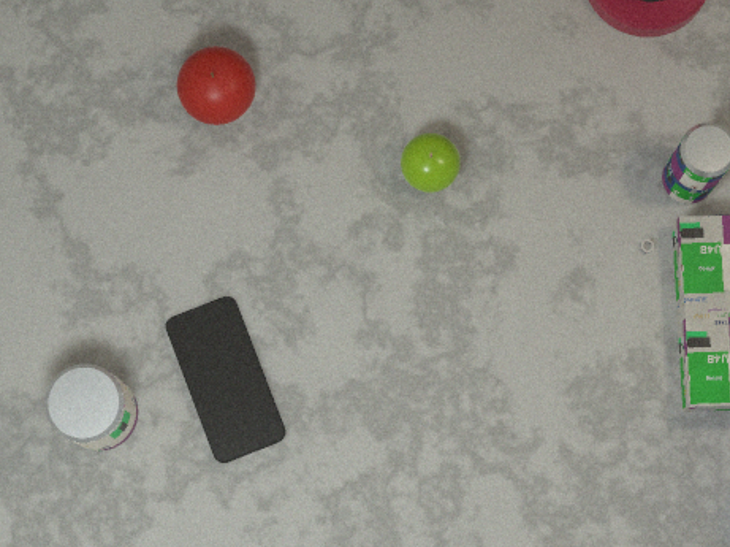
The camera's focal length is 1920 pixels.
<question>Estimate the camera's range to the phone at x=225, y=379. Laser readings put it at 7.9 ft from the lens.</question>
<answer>7.9 ft</answer>
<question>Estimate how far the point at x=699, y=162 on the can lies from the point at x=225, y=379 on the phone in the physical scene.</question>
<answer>2.1 ft</answer>
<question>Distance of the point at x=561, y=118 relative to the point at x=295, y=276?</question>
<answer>1.3 ft</answer>
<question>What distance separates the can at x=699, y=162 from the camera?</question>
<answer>7.5 ft</answer>
